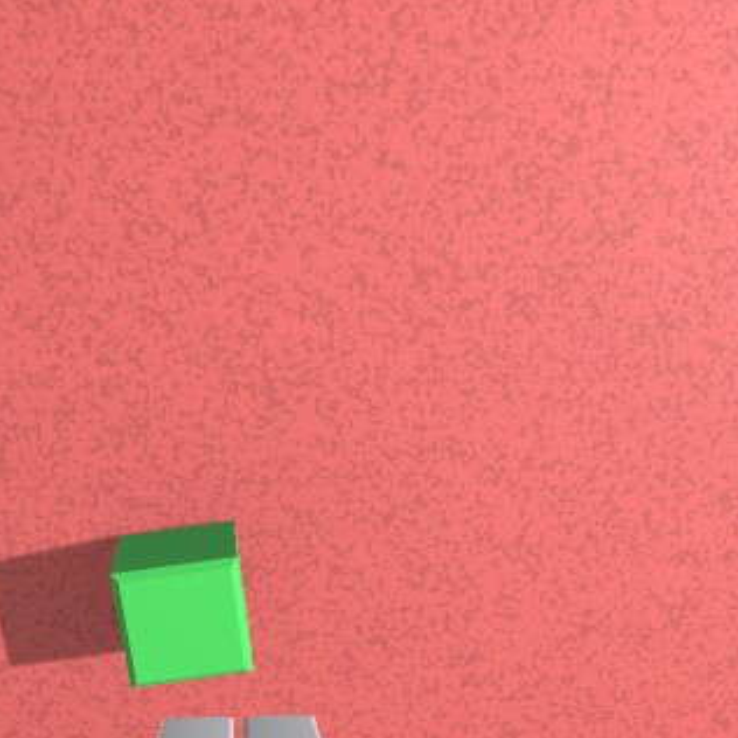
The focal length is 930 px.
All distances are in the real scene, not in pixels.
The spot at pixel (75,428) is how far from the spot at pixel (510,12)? approx. 118 millimetres
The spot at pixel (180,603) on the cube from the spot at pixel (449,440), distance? approx. 67 millimetres
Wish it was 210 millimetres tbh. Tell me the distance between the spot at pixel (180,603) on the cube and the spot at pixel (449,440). approx. 67 millimetres
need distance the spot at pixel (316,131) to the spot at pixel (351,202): approx. 15 millimetres
